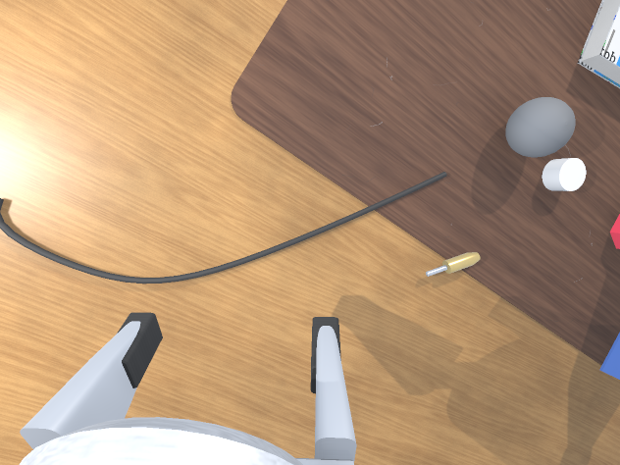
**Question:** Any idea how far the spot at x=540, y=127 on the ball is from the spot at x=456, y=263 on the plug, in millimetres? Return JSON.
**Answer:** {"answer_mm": 111}

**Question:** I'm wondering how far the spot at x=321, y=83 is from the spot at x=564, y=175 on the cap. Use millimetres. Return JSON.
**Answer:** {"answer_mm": 207}

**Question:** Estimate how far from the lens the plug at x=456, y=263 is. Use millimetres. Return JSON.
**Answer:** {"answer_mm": 263}

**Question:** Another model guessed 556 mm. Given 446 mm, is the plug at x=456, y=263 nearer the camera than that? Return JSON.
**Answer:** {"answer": true}

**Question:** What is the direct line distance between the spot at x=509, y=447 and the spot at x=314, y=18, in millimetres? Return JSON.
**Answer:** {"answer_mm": 406}

